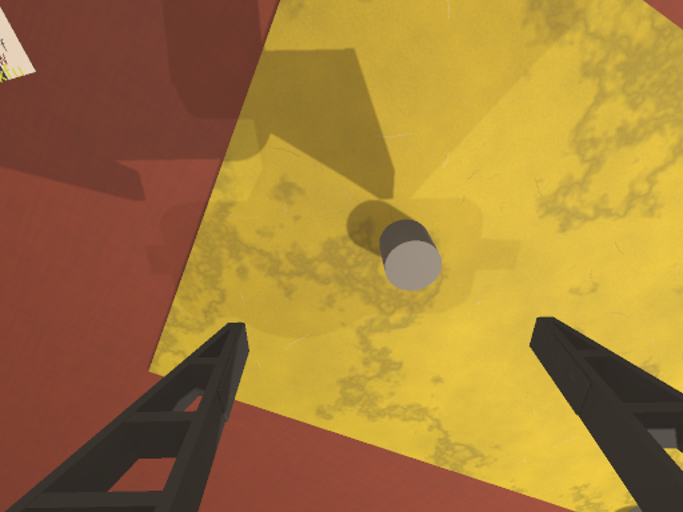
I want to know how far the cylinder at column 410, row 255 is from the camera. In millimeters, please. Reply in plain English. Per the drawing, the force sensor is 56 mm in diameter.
I'd say 152 mm.

